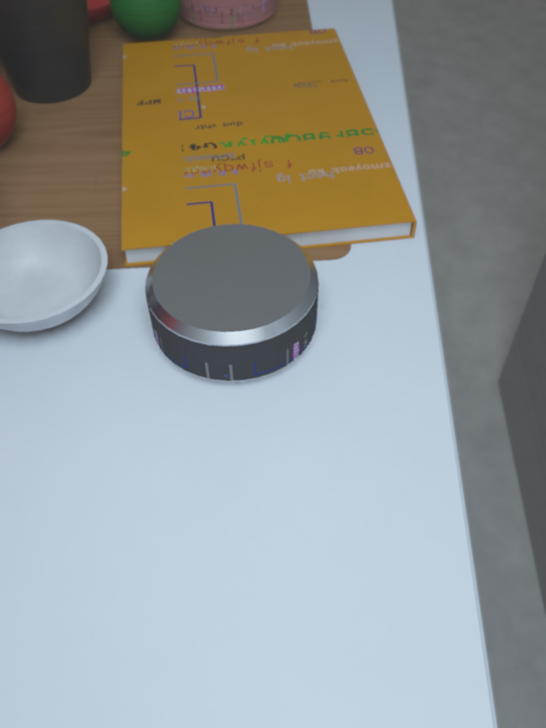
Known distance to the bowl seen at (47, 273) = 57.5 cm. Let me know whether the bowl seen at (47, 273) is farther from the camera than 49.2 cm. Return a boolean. true
